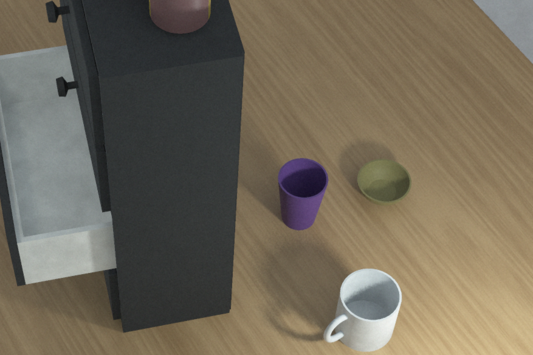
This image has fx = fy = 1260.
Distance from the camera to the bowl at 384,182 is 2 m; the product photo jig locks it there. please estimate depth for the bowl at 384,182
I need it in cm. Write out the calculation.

Depth ≈ 200.0 cm (as stated)
Answer: 200.0 cm
